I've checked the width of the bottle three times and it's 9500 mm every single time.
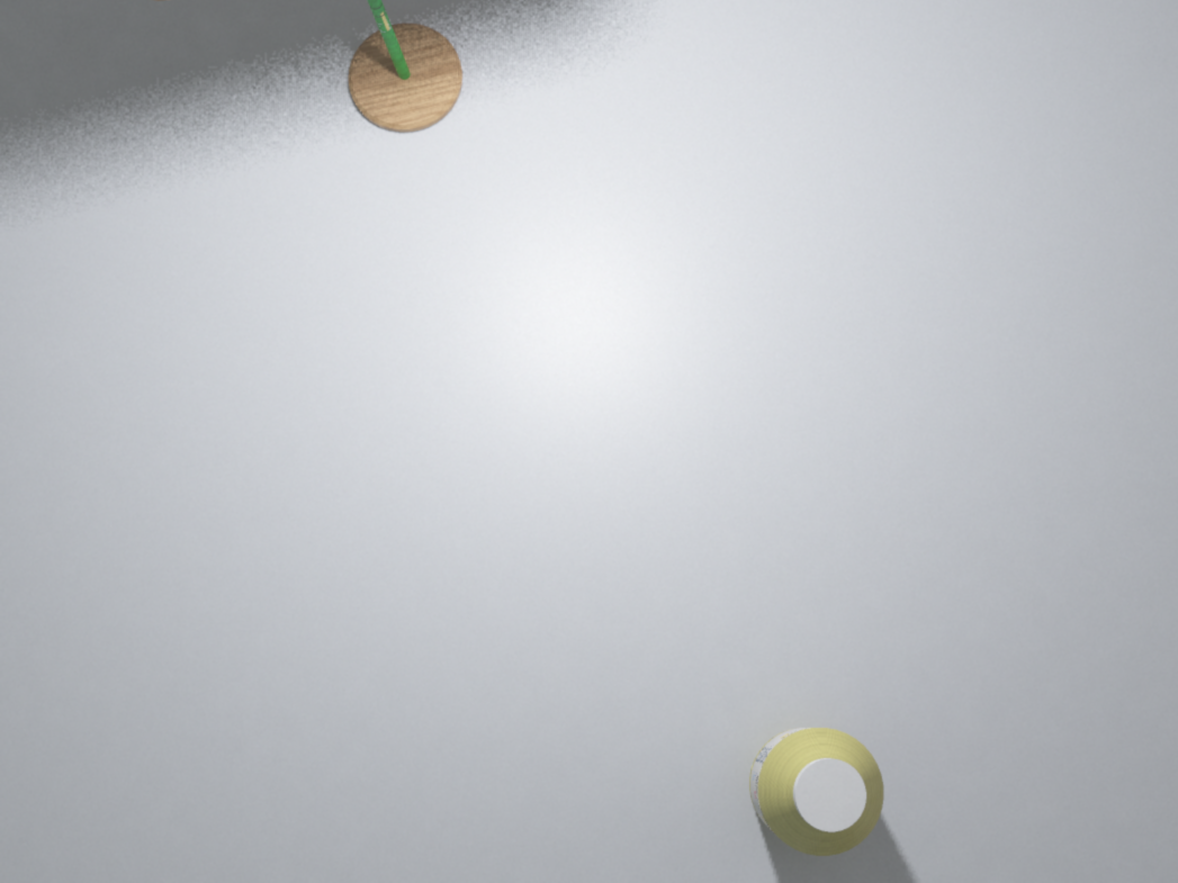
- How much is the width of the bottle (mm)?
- 9500 mm can't be right. It looks like about 63 mm.
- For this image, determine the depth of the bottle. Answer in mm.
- Approx. 692 mm
